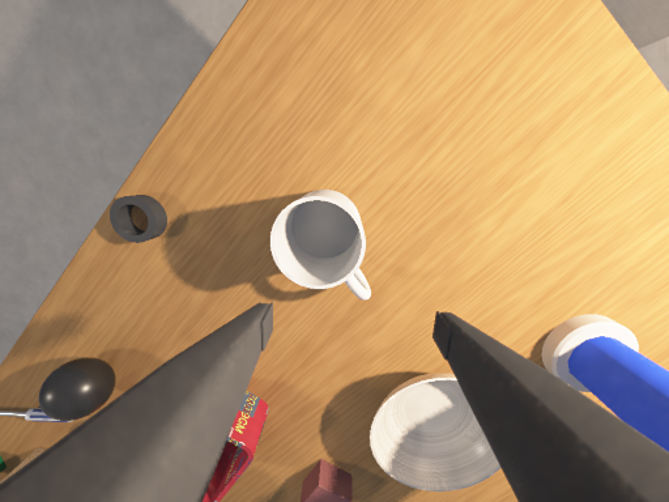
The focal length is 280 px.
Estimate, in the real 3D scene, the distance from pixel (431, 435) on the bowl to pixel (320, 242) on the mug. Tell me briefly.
Somewhere around 0.292 metres.
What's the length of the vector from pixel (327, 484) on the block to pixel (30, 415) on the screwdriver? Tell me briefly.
Estimated: 0.398 metres.
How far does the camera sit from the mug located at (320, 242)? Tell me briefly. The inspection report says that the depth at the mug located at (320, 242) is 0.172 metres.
That's 0.172 metres.
